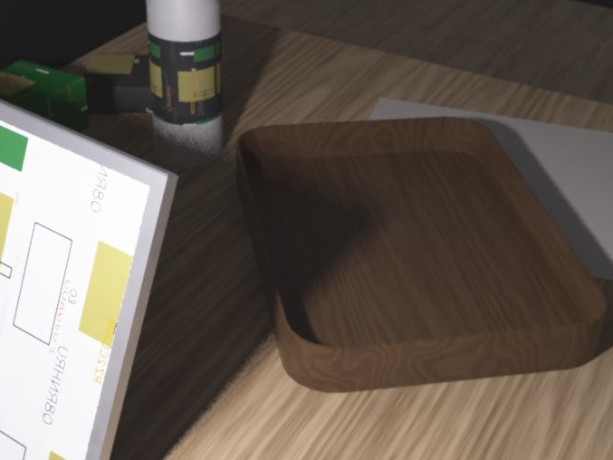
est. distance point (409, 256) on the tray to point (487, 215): 4 inches
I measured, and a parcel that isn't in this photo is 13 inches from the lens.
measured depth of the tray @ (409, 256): 32 inches
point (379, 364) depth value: 27 inches
